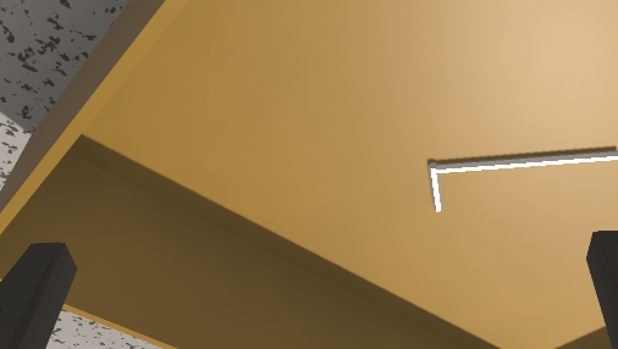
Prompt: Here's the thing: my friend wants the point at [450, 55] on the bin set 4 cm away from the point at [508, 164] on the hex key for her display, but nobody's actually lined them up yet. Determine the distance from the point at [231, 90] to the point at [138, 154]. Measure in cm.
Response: 5.5 cm

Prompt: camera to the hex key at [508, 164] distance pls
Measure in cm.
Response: 26.3 cm

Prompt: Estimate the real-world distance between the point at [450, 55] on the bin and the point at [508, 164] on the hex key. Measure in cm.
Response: 5.7 cm

